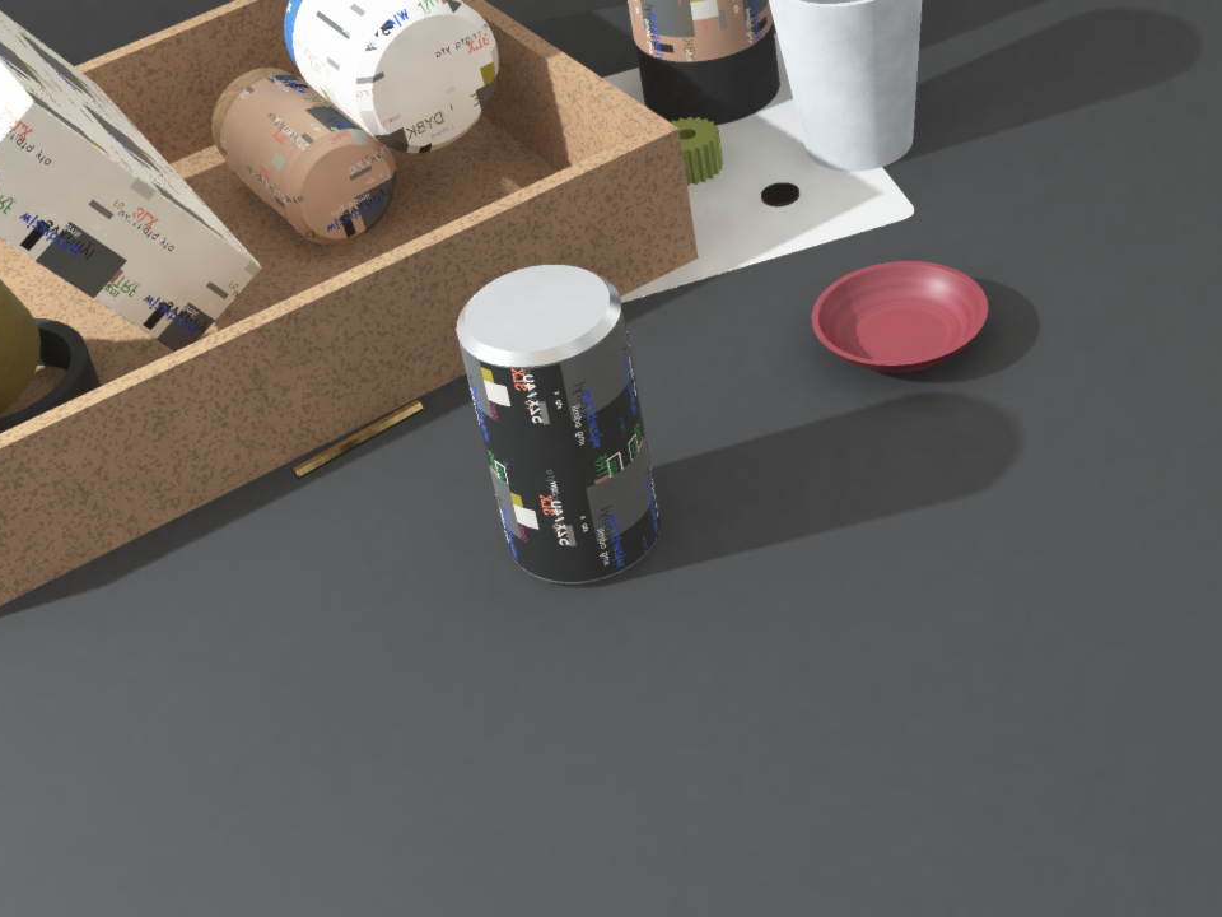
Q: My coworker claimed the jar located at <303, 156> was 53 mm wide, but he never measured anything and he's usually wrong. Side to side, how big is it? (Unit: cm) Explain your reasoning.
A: Distance ~ 110.8 cm
Opposite edges: (265, 200), (339, 109)
Span in pixels = sqrt((339 - 265)**2 + (200 - 109)**2) = 117 px
Focal length ~ 2160 px
Physical span = distance * span in pixels / focal length = 110.8 * 117 / 2160 = 6.0 cm
